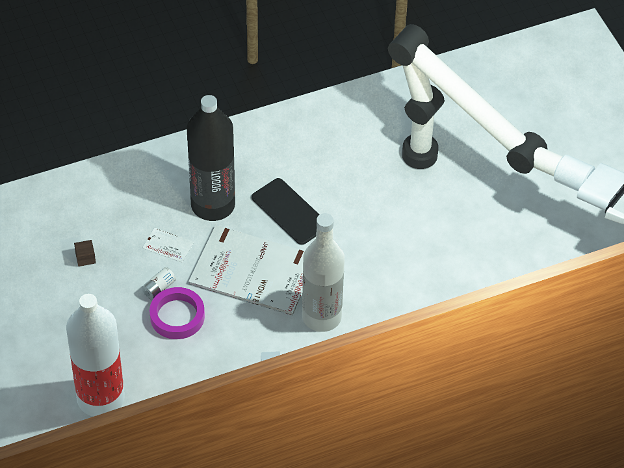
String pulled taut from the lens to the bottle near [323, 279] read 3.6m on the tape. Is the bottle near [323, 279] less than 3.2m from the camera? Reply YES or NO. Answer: NO
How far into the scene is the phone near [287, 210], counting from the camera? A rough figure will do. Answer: About 3.9m
